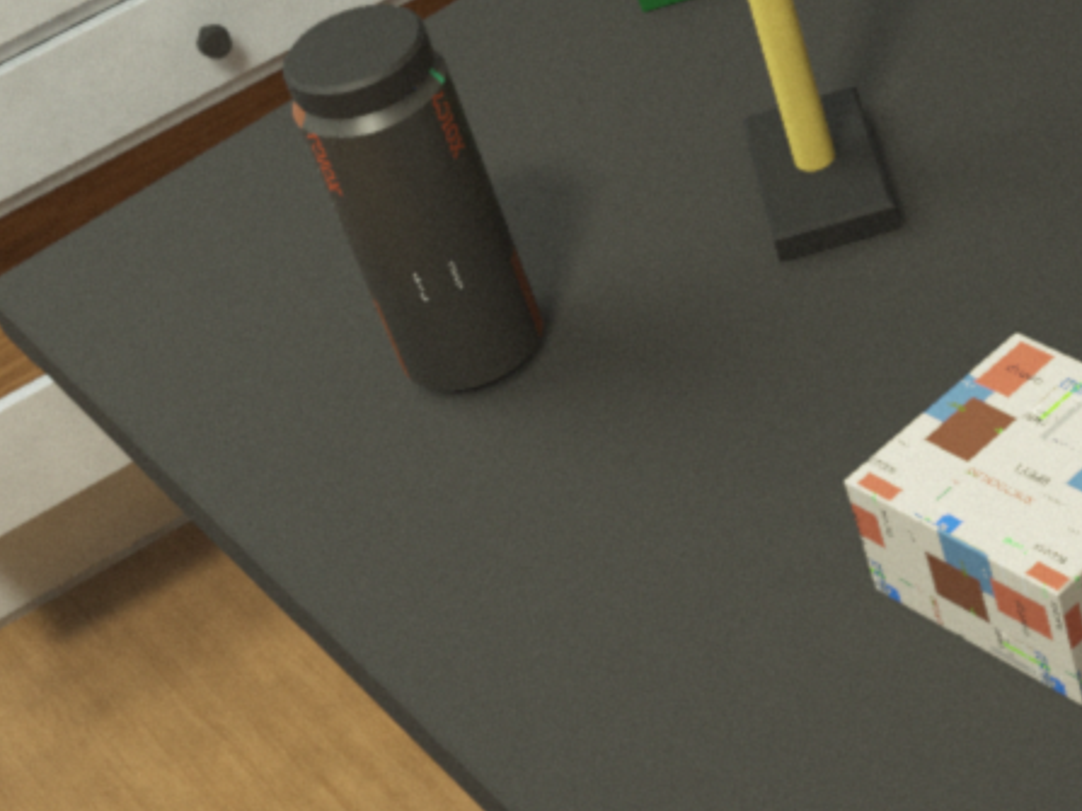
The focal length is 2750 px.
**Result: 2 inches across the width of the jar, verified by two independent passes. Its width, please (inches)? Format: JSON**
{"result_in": 2}

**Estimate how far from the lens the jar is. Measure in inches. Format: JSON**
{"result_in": 35}

